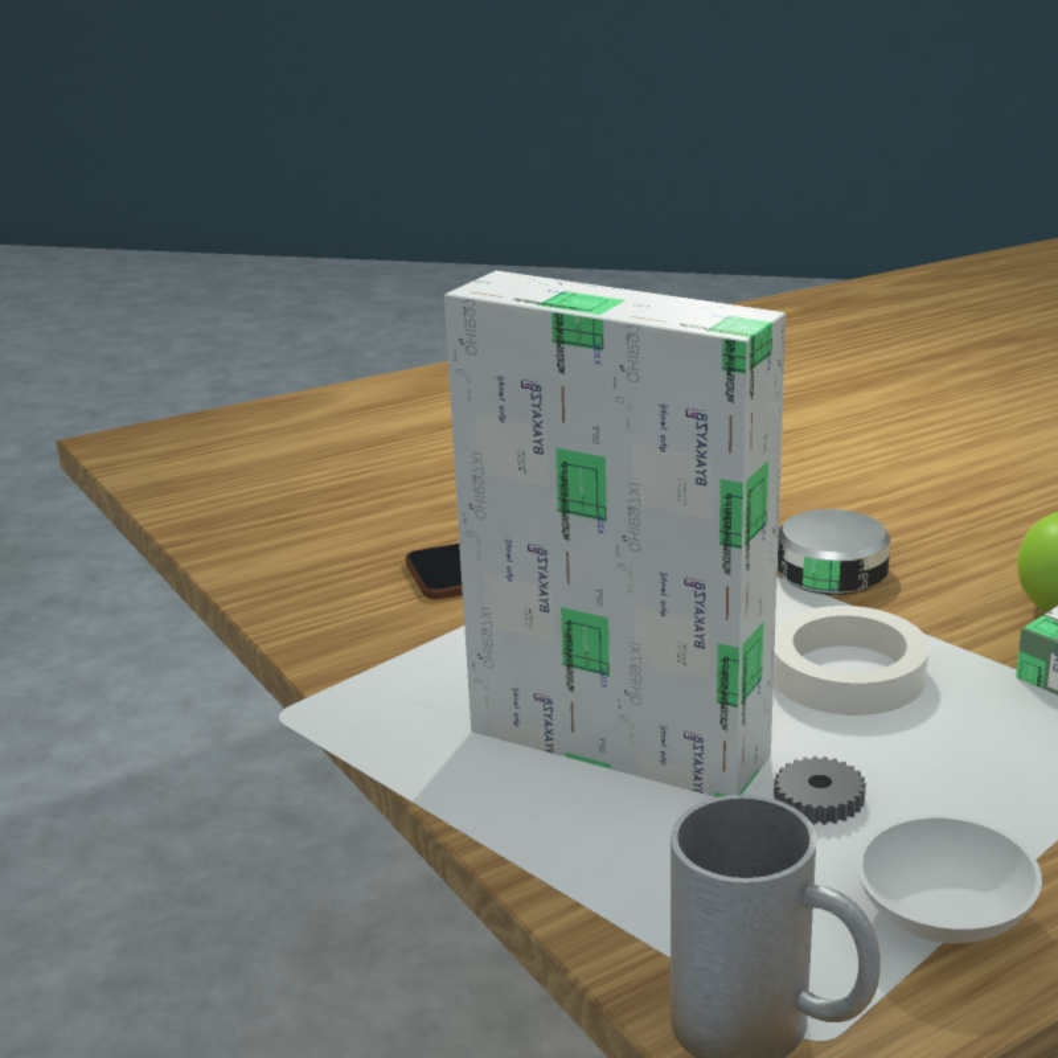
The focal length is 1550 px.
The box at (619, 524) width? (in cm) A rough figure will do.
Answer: 19 cm
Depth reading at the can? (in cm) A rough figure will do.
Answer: 113 cm
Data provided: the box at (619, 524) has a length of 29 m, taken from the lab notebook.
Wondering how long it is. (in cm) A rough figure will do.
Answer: About 29 cm, going by the photo. Is 29 m a typo?
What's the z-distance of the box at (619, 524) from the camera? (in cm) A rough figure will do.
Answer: 86 cm
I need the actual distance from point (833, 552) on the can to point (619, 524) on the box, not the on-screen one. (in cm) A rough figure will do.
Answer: 30 cm
